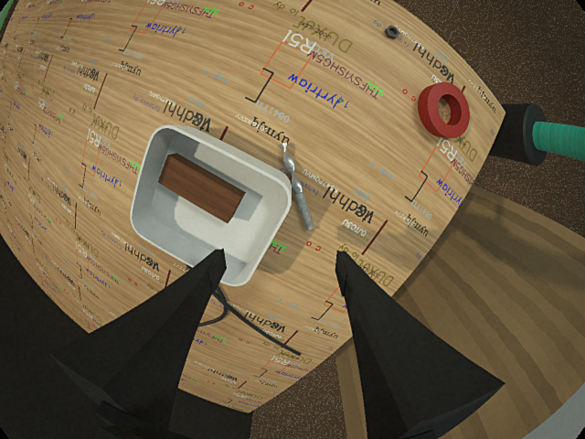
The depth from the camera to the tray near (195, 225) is 22.1 centimeters.
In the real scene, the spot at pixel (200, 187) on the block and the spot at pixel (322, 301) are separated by 18.9 centimeters, point to point.
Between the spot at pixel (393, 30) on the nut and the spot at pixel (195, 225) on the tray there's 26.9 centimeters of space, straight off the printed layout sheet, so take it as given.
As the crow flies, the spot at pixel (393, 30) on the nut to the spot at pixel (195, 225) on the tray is 26.9 centimeters.
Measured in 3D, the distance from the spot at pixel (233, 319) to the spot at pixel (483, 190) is 66.7 centimeters.
